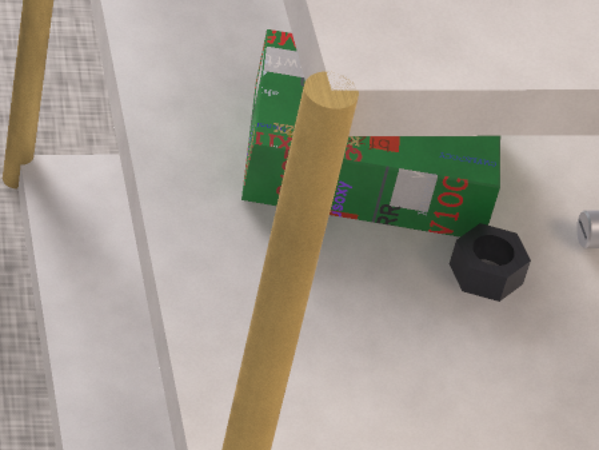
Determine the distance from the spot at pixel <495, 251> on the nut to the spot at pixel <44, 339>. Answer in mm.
322 millimeters.
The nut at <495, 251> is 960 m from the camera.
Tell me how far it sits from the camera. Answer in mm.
Roughly 961 millimeters. The 960 m figure must have the wrong number or unit.
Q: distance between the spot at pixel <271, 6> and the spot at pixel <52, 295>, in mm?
239 millimeters.
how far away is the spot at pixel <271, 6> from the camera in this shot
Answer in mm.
1054 millimeters.
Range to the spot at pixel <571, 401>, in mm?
919 millimeters.
